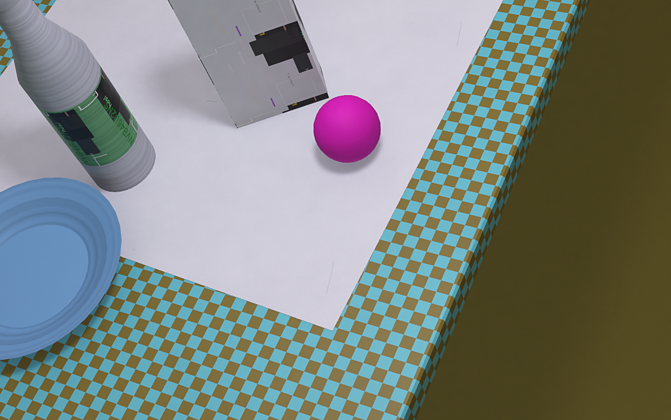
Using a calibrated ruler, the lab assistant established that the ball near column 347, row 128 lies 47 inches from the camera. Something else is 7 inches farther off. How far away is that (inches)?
54
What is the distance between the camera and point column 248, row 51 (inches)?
48.2
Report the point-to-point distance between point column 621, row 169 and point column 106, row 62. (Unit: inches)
54.4
